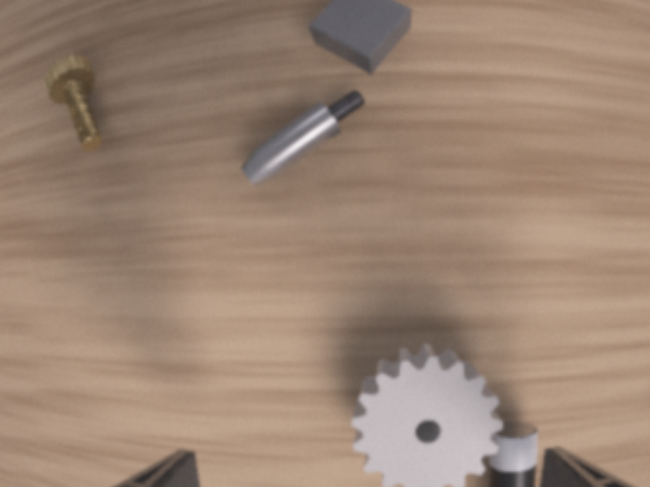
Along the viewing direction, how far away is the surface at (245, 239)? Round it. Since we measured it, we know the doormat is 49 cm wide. The camera is 13 cm from the surface at (245, 239).
